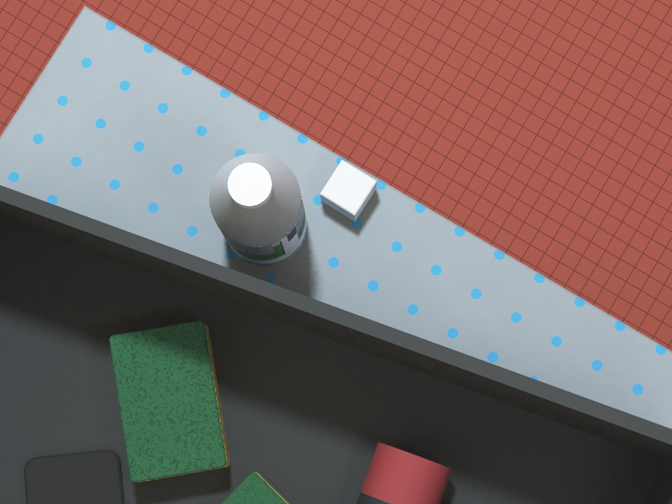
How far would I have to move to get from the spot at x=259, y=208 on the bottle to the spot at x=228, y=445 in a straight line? 228 mm
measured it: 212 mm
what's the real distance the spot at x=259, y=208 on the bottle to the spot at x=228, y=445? 212 mm
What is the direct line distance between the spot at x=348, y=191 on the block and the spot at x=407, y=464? 204 mm
